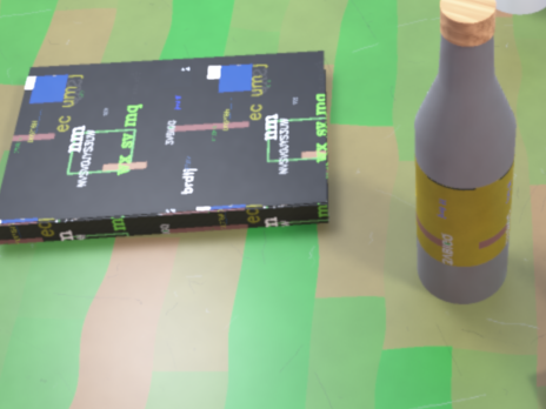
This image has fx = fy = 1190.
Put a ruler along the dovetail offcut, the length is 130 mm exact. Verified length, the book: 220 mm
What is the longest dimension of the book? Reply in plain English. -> The stated value is 220 mm.
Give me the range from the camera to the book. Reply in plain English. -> The camera is 827 mm from the book.
